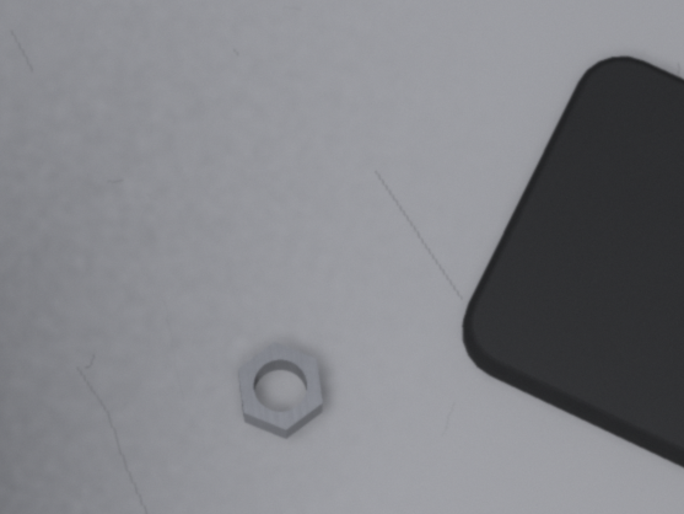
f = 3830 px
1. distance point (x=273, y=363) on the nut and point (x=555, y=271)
About 61 mm
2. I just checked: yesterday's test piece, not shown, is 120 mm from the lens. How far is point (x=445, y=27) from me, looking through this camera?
About 805 mm
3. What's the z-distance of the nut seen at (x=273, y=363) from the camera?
About 778 mm
